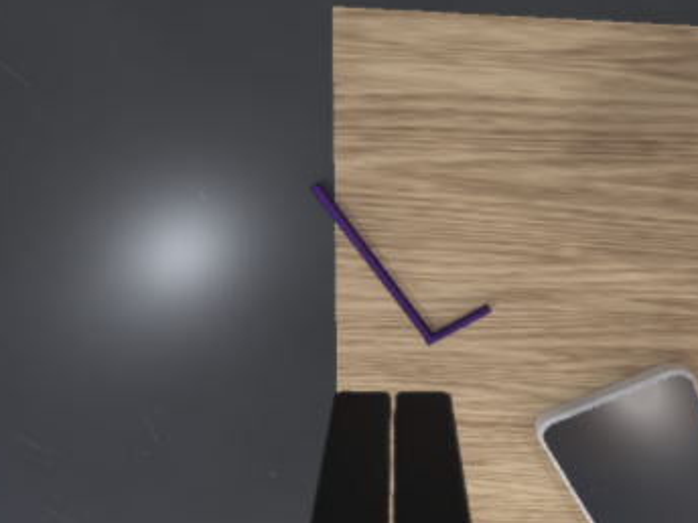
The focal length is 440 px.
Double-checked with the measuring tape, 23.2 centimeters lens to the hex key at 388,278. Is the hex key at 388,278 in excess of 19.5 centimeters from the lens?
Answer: Yes
